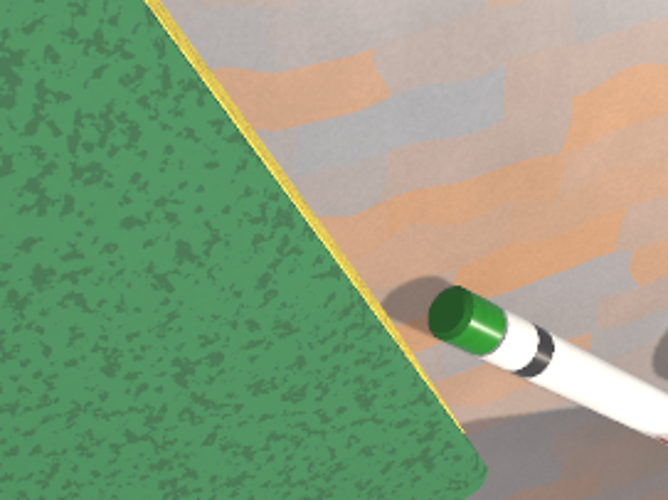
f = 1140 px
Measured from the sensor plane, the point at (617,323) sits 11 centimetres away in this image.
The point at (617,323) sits 11 centimetres from the camera.
